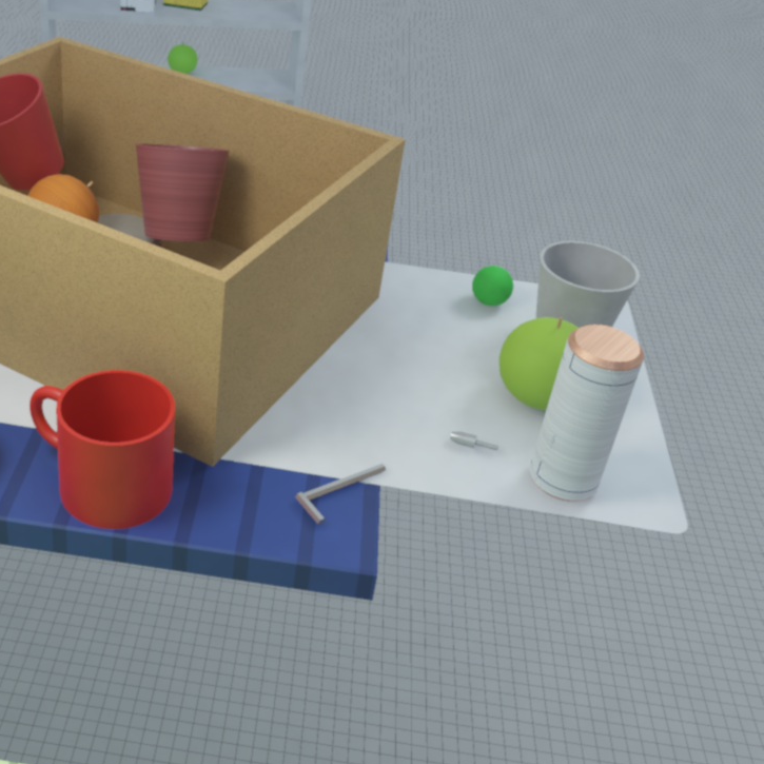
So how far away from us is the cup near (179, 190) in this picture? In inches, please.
37 inches

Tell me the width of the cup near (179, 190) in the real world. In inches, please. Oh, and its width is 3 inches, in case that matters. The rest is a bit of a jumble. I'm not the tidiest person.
3 inches

